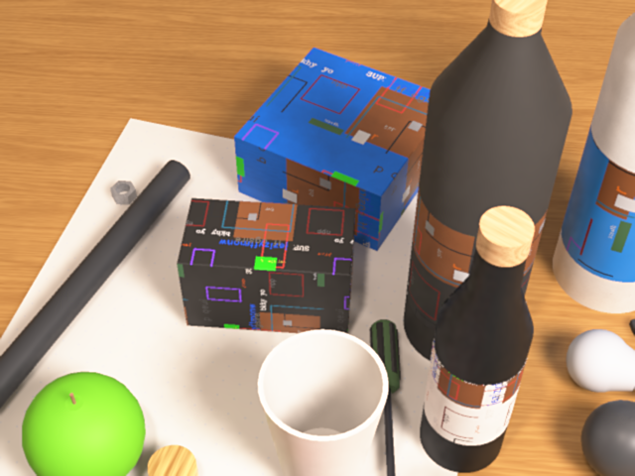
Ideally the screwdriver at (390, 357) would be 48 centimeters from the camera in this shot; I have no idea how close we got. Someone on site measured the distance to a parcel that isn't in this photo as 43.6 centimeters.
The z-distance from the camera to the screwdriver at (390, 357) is 76 centimeters.
